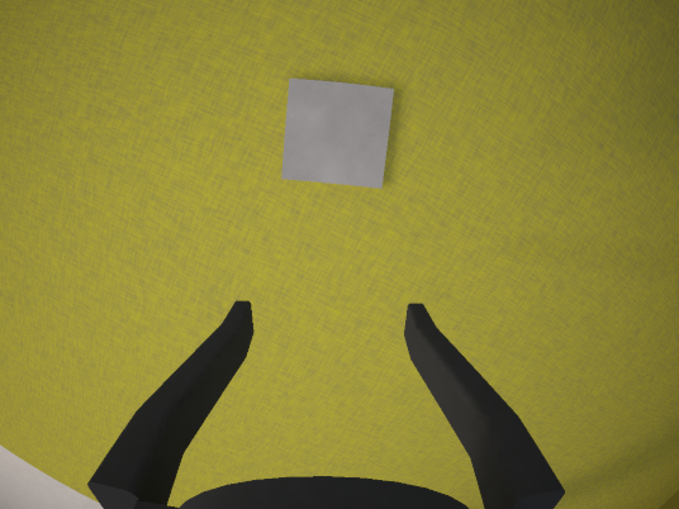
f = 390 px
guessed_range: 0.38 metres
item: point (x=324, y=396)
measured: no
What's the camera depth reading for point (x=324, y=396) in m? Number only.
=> 0.339
